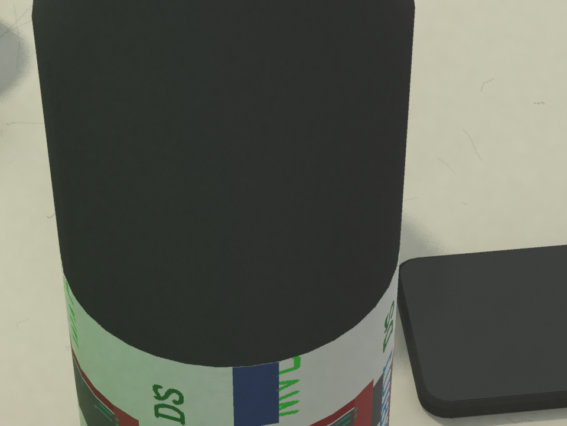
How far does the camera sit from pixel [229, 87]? About 39.6 centimetres
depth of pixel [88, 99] About 40.6 centimetres
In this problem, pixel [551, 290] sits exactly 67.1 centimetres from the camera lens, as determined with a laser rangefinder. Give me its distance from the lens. 67.1 centimetres
